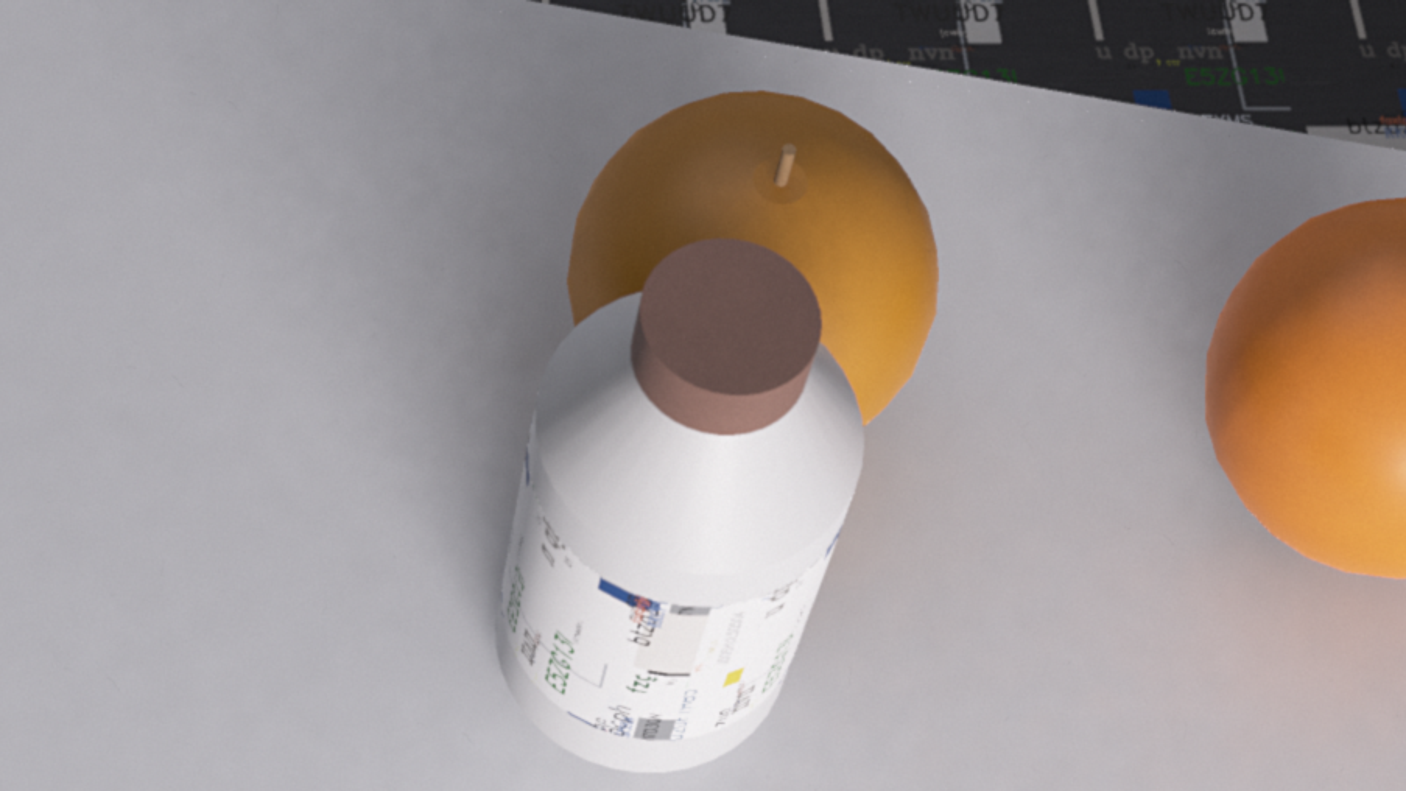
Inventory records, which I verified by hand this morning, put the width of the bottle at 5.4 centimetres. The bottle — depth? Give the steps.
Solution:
True span ≈ 5.4 cm (your figure)
Endpoints: (526, 453), (830, 555)
Span in the image = √((830 - 526)² + (555 - 453)²) = 321 px
Focal length ≈ 3230 px
Depth = focal length · true span / span in the image = 3230 · 5.4 / 321 = 54.3 cm
